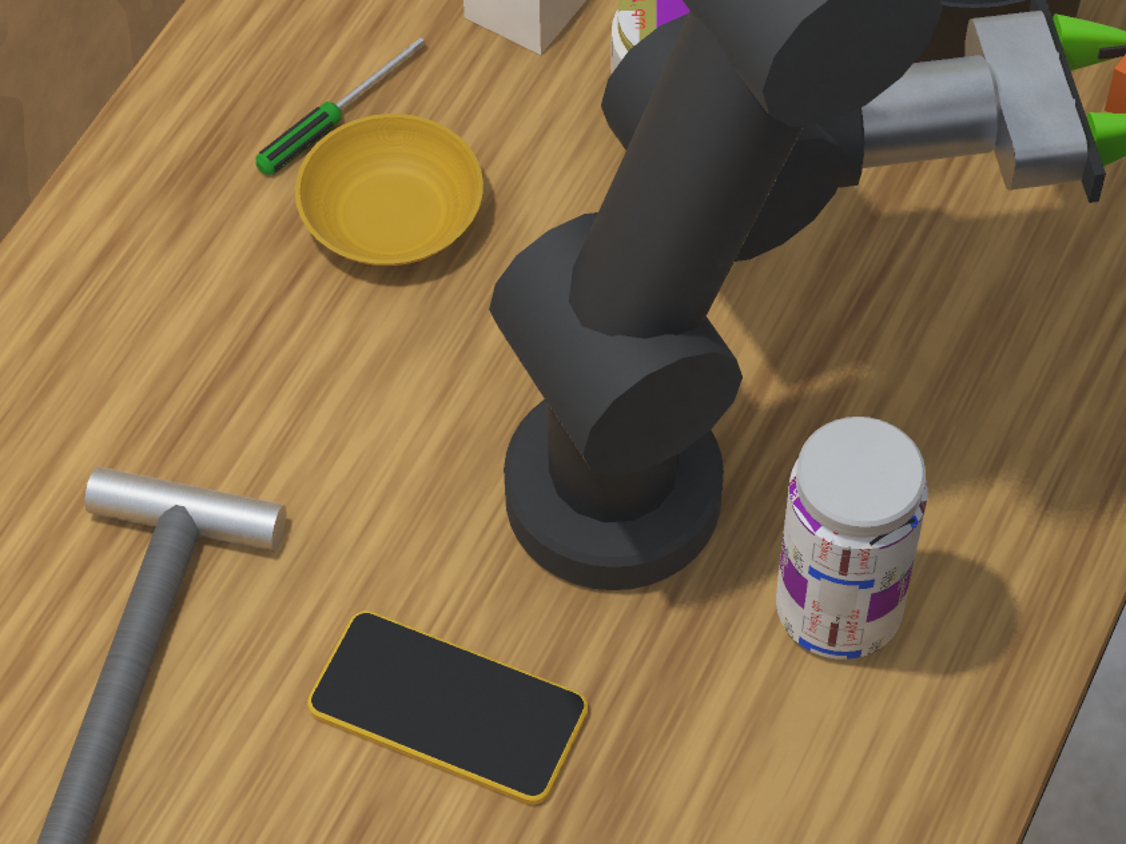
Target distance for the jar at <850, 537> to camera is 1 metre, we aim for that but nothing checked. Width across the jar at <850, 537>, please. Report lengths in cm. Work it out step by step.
Depth ≈ 136.7 cm
Opposite edges: (785, 524), (916, 550)
Apparent size = √((916 − 785)² + (550 − 524)²) = 134 px
Focal length ≈ 2630 px
Real size = depth × apparent size / focal length = 136.7 × 134 / 2630 = 7.0 cm
